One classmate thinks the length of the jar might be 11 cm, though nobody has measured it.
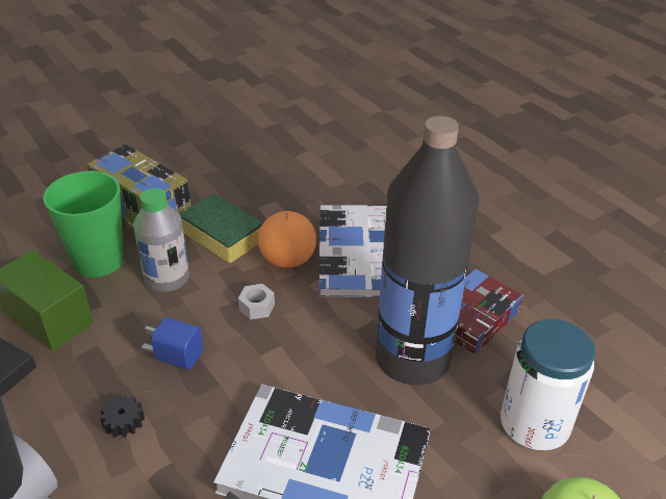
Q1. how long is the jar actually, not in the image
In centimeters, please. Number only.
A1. 13.8

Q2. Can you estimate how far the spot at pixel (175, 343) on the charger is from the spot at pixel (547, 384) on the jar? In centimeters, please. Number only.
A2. 39.6

